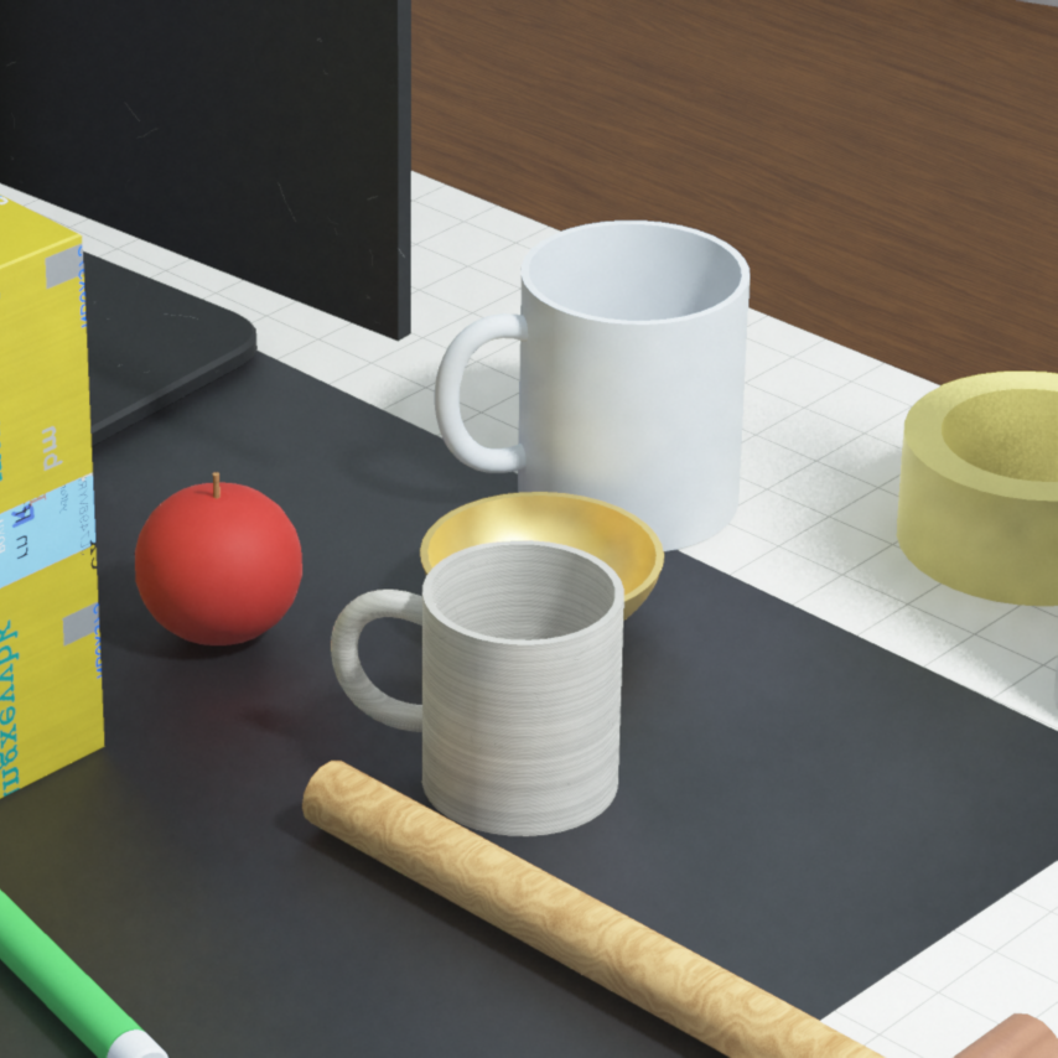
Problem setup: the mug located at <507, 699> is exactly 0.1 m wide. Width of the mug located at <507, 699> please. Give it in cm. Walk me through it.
Actual size ≈ 10.0 cm, as given
Answer: 10.0 cm
